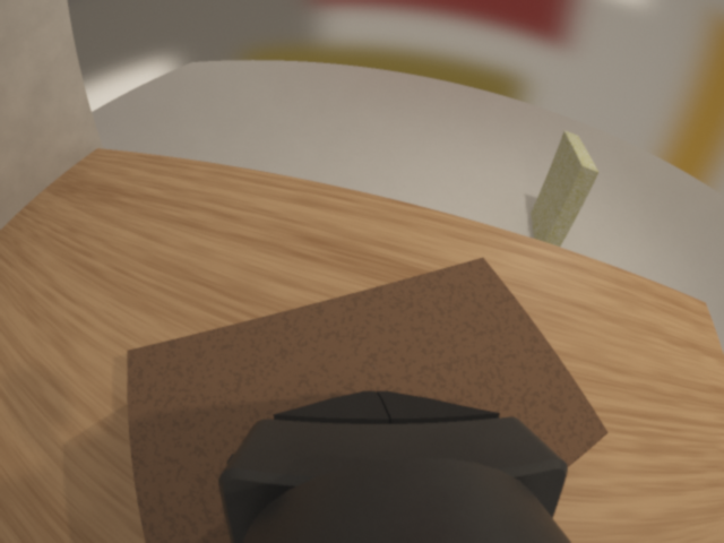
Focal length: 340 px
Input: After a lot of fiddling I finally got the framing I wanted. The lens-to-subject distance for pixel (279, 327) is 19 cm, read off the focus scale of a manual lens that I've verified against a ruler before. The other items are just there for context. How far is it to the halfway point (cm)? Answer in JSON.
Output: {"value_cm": 9.5}
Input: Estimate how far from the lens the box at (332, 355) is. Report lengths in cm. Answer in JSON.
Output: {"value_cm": 18}
